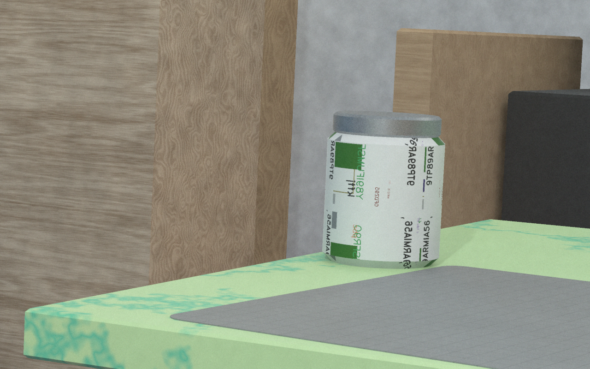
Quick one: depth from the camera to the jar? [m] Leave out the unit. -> 1.32
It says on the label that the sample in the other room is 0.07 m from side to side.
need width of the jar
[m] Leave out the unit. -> 0.08
